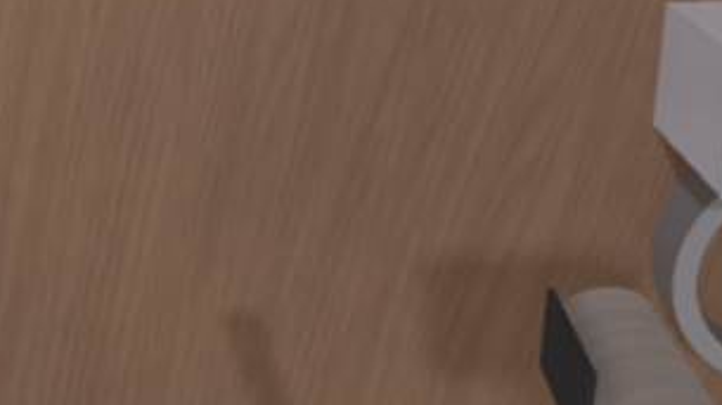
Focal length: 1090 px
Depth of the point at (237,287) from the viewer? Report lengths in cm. 40.4 cm
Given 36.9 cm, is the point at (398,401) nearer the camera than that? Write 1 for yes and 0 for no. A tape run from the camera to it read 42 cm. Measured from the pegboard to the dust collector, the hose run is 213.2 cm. 0
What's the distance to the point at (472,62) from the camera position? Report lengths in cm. 36.5 cm
